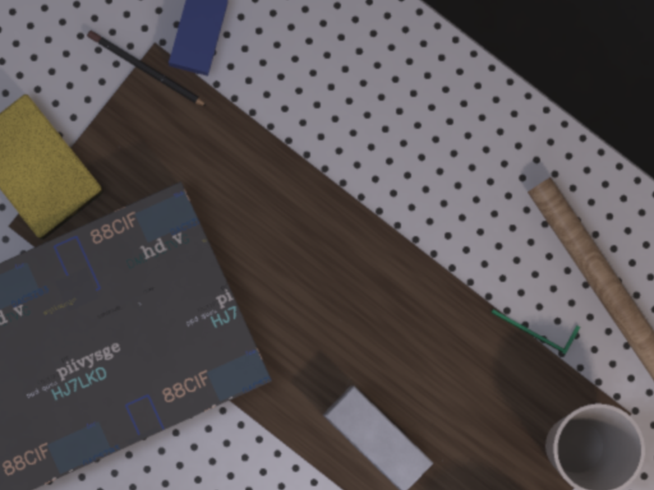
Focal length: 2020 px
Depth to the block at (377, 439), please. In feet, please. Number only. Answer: 5.7
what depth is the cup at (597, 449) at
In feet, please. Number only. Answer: 5.9
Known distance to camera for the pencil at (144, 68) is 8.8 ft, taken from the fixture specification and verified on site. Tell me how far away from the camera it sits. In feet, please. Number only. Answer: 8.8
